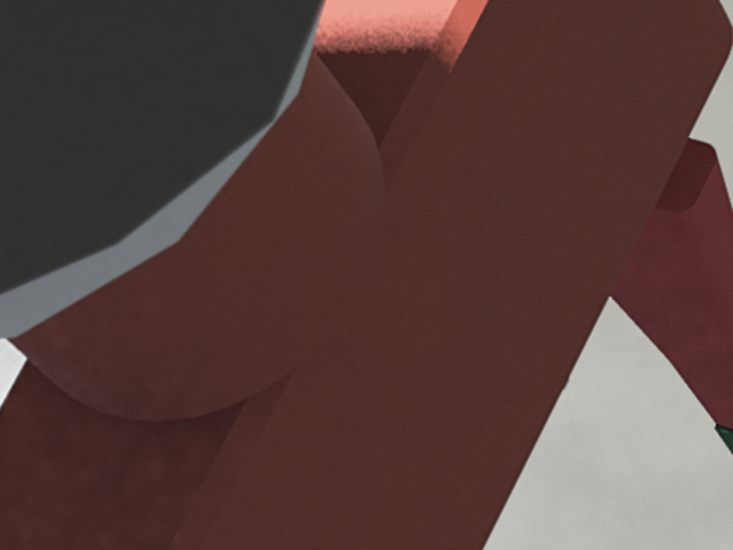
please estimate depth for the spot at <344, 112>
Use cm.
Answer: around 31.1 cm
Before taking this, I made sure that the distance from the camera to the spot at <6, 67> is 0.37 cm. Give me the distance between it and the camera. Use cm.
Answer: I think there's been a mix-up: it looks like 21.4 cm, not 0.37 cm.
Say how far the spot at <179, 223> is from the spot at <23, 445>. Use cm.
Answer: around 6.9 cm
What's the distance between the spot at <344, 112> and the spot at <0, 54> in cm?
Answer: around 10.2 cm
